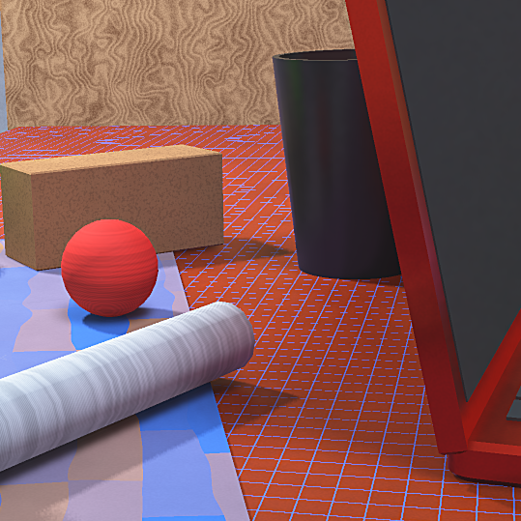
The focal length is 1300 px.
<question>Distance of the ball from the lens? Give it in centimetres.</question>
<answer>The ball sits about 51.1 cm away.</answer>
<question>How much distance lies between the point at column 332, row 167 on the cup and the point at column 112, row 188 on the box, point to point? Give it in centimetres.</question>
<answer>I get 11.3 cm.</answer>
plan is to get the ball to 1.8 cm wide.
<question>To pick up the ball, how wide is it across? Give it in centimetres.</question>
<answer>Somewhere near 3.9 cm.</answer>
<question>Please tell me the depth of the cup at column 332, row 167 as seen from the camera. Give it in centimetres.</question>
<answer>It's about 57.3 cm away.</answer>
